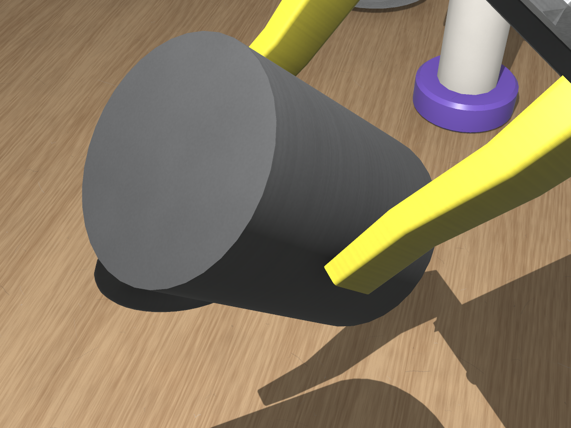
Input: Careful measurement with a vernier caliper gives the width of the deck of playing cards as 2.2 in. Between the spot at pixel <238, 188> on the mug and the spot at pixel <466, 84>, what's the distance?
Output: roughly 24 in
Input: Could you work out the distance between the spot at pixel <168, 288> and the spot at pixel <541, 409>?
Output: roughly 16.5 in
